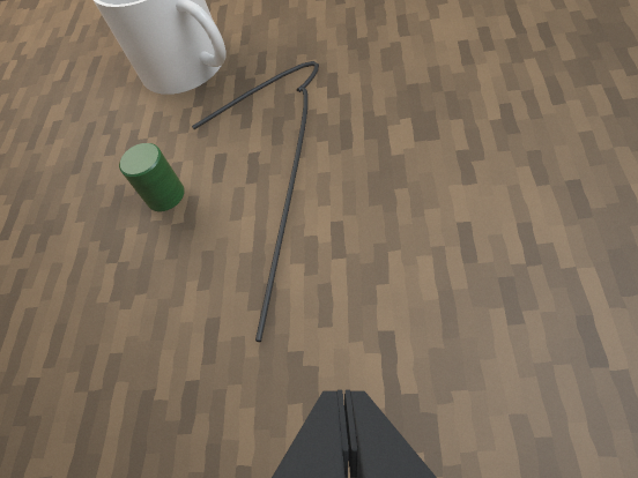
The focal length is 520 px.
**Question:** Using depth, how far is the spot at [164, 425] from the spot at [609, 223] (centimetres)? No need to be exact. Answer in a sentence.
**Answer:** Measured in 3D, the distance from the spot at [164, 425] to the spot at [609, 223] is 31 centimetres.

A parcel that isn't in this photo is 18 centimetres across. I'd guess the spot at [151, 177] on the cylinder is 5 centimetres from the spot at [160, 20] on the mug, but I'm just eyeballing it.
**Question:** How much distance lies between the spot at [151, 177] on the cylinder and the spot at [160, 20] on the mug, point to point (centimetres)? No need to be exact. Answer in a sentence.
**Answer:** Going straight from the spot at [151, 177] on the cylinder to the spot at [160, 20] on the mug covers 14 centimetres.

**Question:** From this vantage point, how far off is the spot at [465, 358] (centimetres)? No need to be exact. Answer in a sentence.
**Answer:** The depth of the spot at [465, 358] is 31 centimetres.

